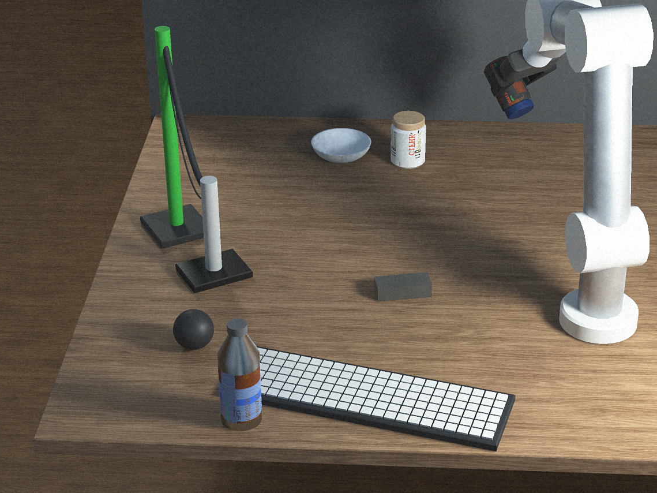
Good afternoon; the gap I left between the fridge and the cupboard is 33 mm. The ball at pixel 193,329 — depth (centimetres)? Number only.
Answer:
236
